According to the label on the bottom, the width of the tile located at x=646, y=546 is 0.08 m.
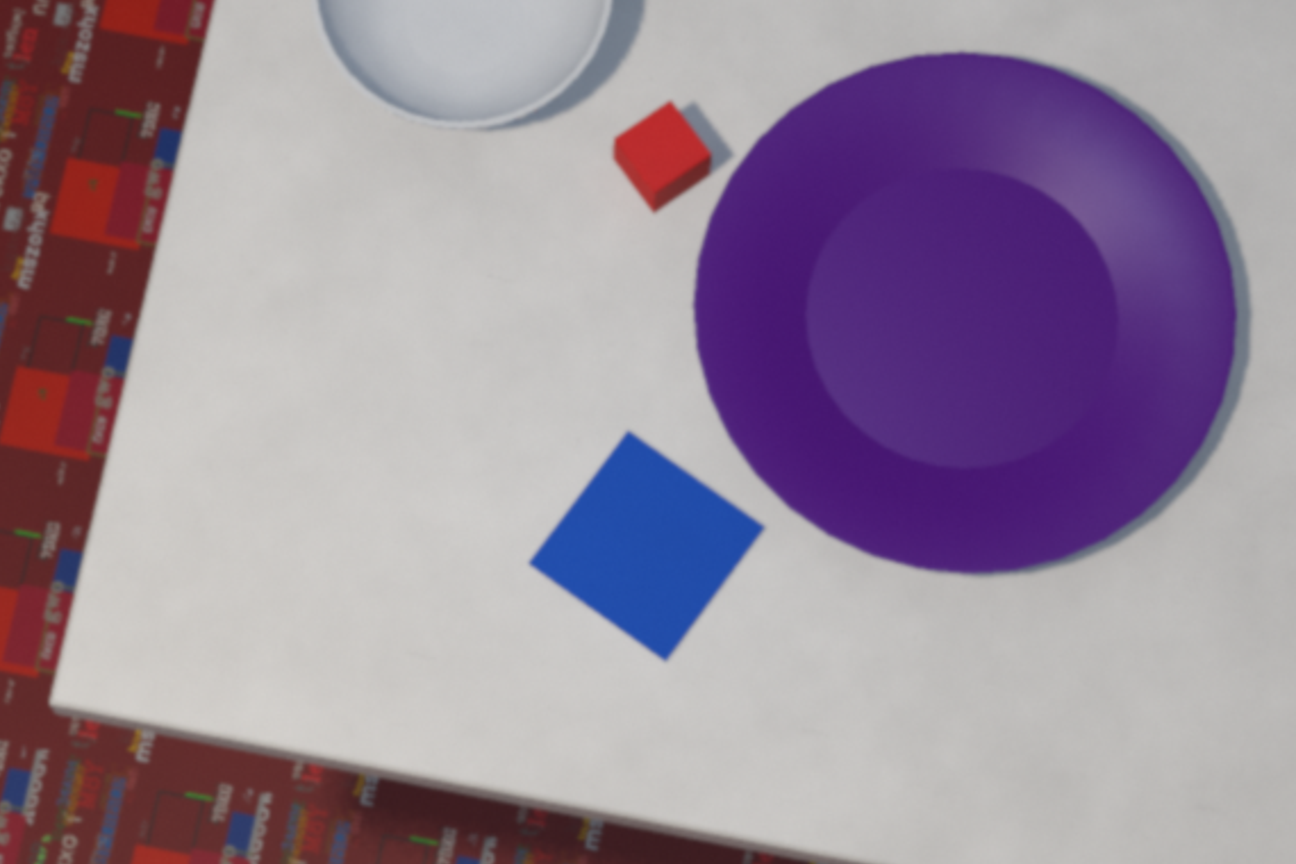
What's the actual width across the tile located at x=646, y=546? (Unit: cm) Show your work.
Physical span = 8.0 cm (from the question)
So the width is 8.0 cm.
